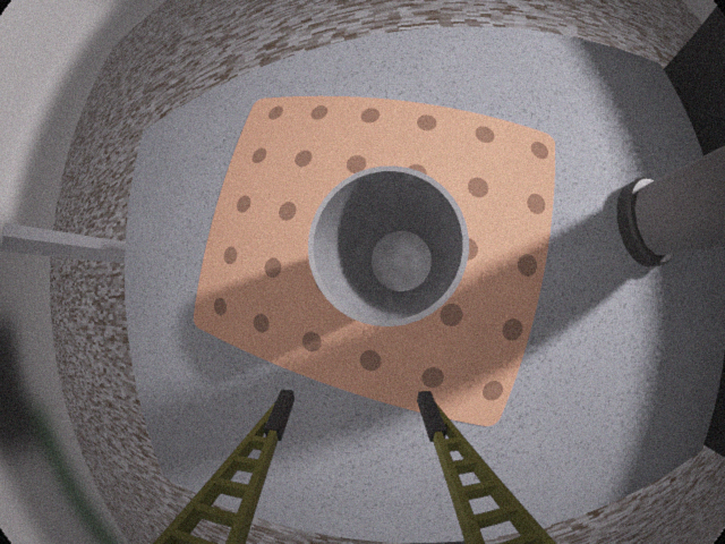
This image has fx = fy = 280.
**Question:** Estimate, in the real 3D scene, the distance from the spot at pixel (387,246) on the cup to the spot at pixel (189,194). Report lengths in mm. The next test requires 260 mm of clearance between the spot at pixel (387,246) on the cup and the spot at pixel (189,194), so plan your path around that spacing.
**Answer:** ~257 mm

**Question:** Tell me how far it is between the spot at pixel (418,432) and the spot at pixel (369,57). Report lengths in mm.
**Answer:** ~393 mm

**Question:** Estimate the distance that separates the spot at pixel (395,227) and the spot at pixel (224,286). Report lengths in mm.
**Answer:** ~186 mm

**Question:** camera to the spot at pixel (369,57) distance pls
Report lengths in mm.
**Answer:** ~248 mm

